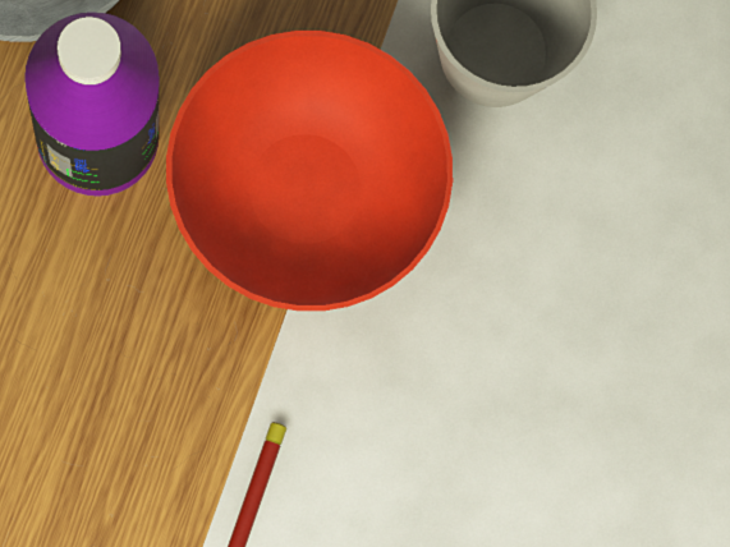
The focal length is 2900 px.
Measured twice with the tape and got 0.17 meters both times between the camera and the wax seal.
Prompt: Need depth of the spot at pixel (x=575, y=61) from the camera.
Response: Estimated at 1.51 meters.

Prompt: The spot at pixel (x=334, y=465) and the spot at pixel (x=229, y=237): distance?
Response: It comes to 0.13 meters.

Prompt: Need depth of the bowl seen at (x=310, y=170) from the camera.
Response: Looks like 1.57 meters.

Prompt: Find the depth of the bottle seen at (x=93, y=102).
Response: Around 1.42 meters.

